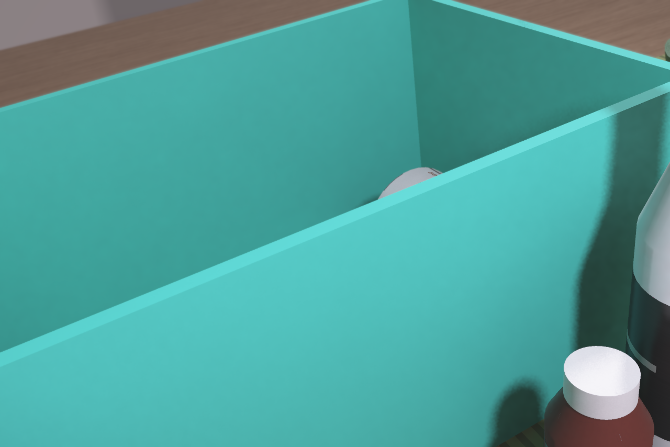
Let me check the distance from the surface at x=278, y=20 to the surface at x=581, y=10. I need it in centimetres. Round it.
approximately 157 cm

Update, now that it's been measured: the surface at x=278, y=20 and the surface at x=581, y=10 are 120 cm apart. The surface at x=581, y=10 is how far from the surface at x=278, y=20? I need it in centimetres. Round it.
120 cm

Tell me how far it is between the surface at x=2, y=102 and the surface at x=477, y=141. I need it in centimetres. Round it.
approximately 268 cm

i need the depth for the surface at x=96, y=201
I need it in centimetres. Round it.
approximately 39 cm

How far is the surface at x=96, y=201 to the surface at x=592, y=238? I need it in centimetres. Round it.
approximately 24 cm

